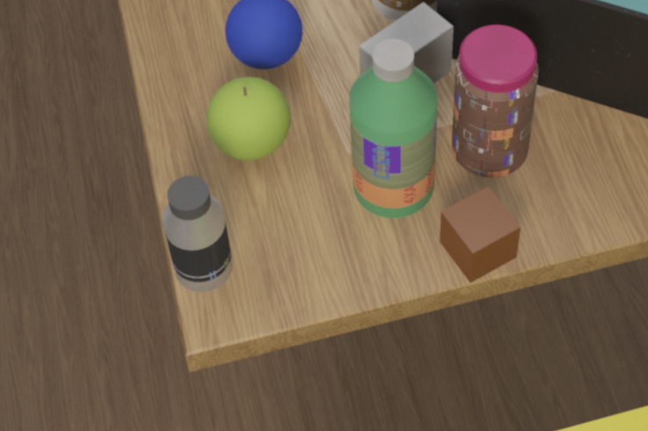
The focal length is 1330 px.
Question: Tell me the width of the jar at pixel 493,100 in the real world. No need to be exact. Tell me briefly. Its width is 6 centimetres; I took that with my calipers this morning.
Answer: 6 centimetres wide.

